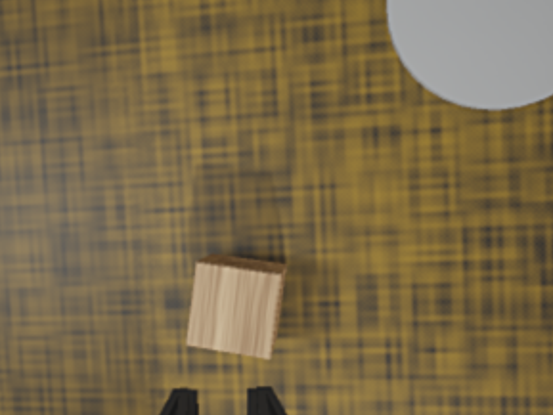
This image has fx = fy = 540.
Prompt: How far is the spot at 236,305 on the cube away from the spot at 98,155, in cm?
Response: Roughly 10.3 cm.

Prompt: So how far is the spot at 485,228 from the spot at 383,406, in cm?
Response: Roughly 9.1 cm.

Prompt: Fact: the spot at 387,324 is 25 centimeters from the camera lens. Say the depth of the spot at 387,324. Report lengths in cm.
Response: 25 cm.

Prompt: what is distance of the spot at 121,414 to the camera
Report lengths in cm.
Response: Roughly 26 cm.

